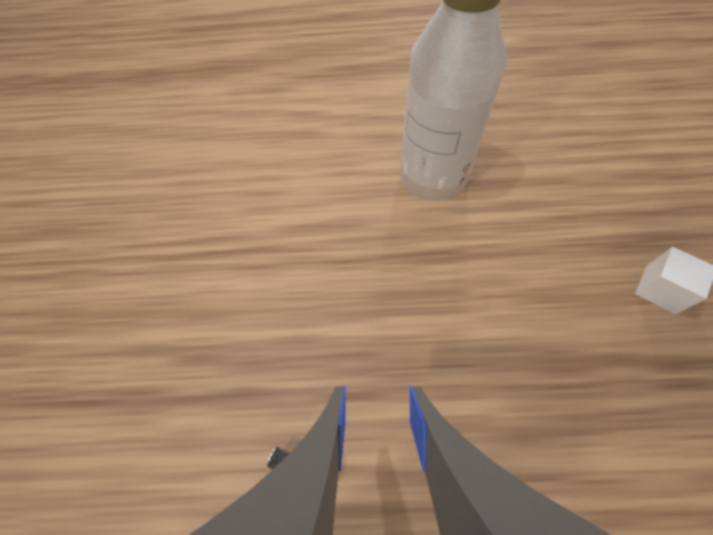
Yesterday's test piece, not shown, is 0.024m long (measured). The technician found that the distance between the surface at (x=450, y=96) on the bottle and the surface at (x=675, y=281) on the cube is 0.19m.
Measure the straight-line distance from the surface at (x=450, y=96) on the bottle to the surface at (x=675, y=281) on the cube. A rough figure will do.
0.19m
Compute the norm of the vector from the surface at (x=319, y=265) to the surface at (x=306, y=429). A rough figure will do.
0.12m
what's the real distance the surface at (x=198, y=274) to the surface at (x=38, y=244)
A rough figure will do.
0.14m
